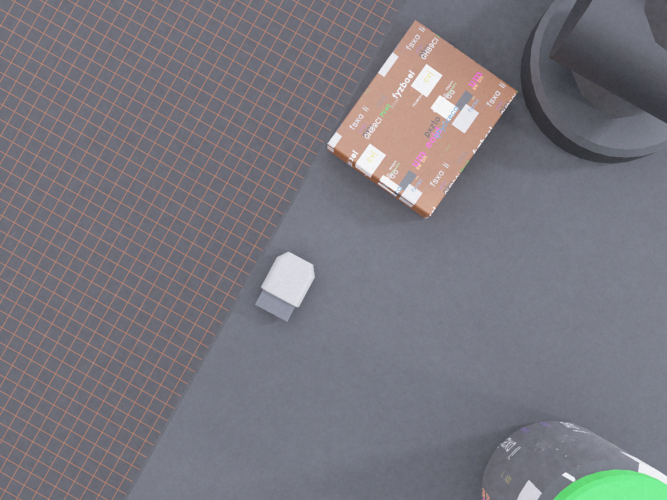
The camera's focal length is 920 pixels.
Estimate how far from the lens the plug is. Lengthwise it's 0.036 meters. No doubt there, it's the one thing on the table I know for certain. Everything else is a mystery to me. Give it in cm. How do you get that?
True size ≈ 3.6 cm (given)
Edges: (271, 313), (300, 258)
Apparent size = sqrt((300 - 271)^2 + (313 - 258)^2) = 62 px
Distance from the camera = focal length * true size / apparent size = 920 * 3.6 / 62 = 53.4 cm
